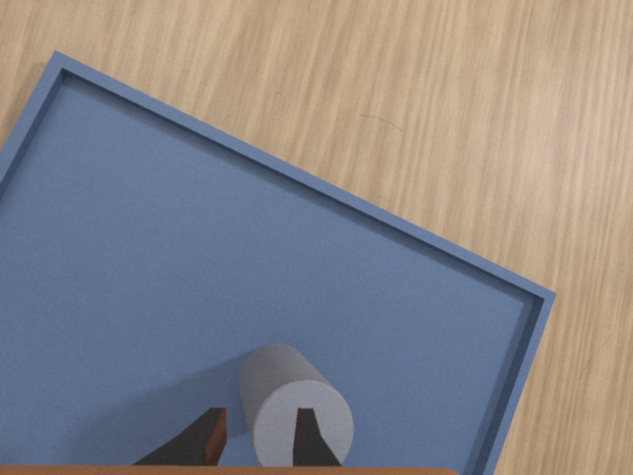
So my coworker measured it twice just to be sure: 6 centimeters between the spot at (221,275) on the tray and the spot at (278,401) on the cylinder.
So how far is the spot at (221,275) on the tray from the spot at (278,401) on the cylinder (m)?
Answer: 0.06 m.
